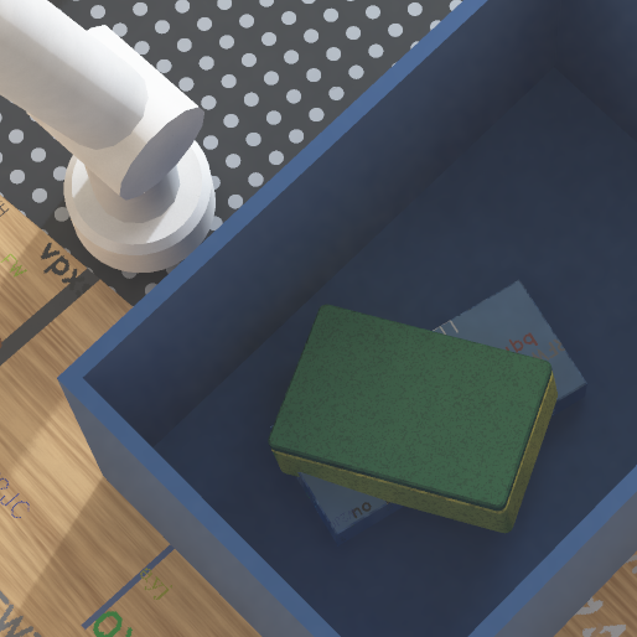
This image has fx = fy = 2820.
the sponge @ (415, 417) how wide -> ~0.08 m.
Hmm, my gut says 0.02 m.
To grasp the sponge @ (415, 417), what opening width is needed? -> ~0.08 m.
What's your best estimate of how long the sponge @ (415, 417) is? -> ~0.12 m.
